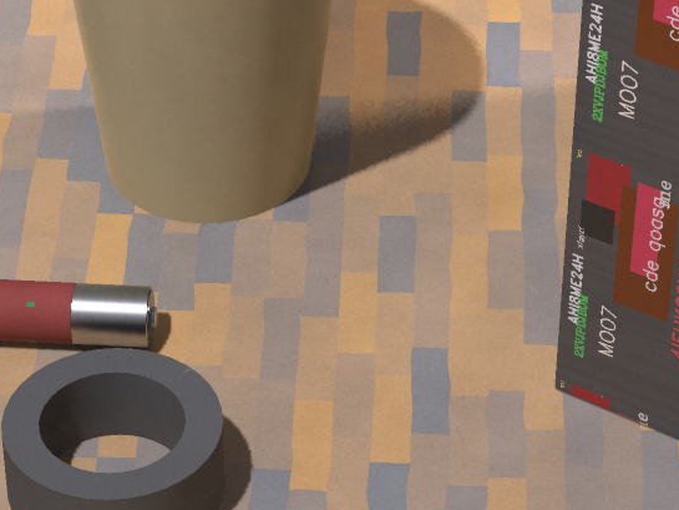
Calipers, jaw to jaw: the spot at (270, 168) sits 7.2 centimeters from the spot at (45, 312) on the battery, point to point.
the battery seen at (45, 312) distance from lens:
67.8 centimeters.
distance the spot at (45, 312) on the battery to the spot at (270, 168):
7.2 centimeters.
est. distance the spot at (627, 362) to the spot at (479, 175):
9.5 centimeters.
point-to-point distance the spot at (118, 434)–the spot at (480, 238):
10.9 centimeters.
